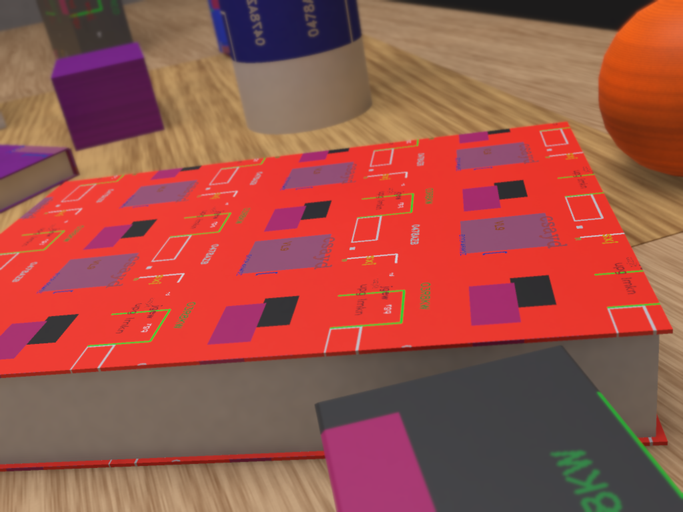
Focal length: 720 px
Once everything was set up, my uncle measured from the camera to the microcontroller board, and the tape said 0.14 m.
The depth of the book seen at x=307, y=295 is 0.173 m.
